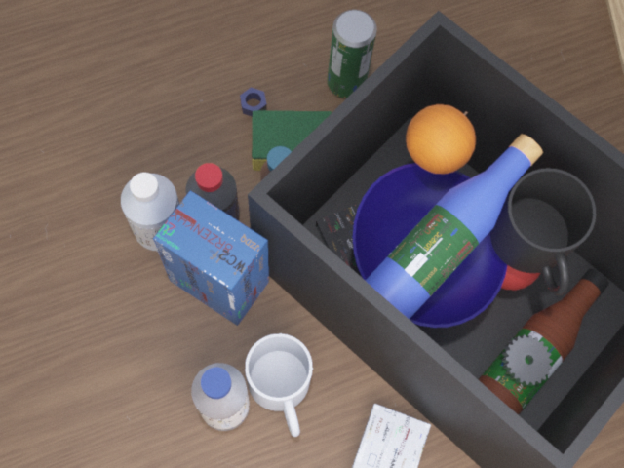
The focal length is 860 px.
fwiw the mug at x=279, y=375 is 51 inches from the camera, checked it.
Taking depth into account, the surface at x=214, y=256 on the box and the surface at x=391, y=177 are 11 inches apart.
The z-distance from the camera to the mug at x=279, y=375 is 51 inches.
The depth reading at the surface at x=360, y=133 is 50 inches.
